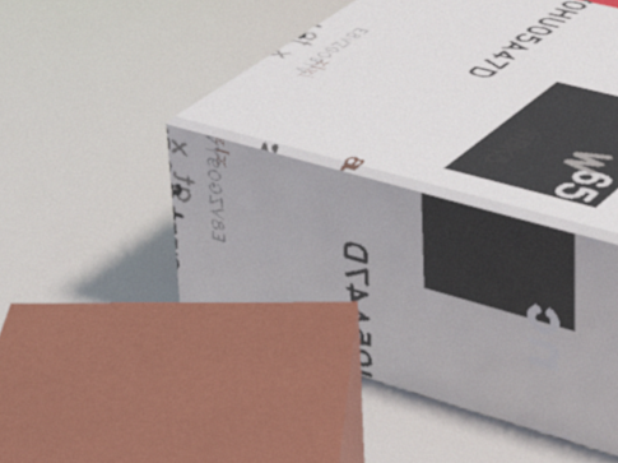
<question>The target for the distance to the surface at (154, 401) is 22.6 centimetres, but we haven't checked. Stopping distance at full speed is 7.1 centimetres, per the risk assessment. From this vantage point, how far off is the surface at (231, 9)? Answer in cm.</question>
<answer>It's 38.3 centimetres away.</answer>
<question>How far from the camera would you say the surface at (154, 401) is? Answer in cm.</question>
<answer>22.7 centimetres.</answer>
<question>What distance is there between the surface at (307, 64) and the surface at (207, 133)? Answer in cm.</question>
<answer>Estimated: 1.9 centimetres.</answer>
